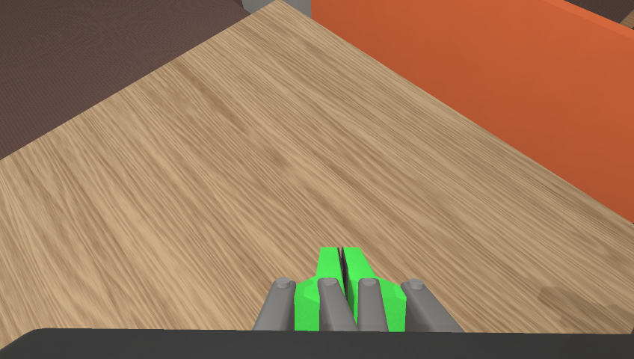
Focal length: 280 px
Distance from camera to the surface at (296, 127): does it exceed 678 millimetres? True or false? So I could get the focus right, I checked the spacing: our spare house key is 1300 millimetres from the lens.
False
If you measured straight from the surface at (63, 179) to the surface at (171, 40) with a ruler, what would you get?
1540 millimetres
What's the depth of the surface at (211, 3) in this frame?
1825 millimetres
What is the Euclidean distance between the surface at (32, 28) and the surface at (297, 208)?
2390 millimetres
